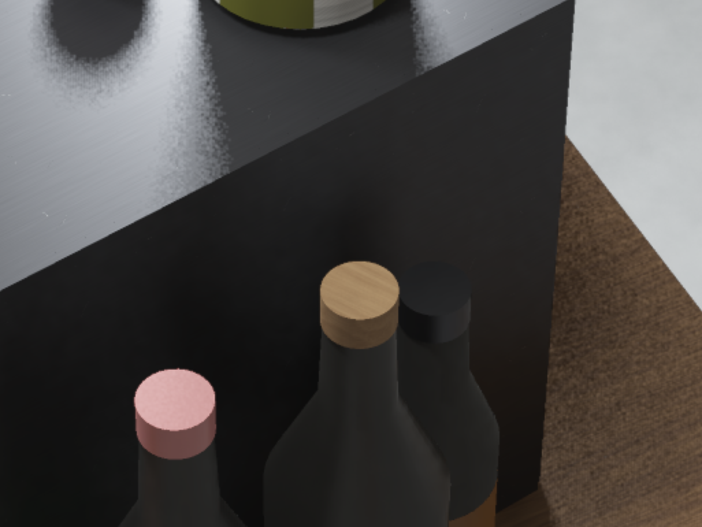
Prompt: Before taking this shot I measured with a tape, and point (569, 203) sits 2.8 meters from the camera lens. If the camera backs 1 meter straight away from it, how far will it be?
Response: 3.8 meters.

